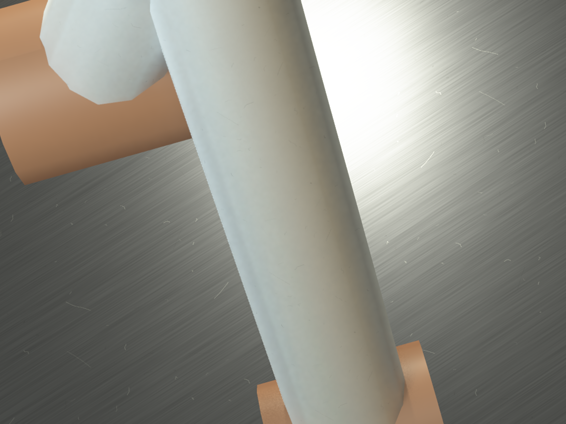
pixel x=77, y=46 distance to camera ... 109 centimetres.
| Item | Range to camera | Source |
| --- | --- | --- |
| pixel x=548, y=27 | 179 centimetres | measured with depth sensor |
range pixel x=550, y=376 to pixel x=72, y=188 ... 45 centimetres.
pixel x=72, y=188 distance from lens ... 179 centimetres.
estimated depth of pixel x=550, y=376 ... 162 centimetres.
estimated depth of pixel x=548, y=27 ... 179 centimetres.
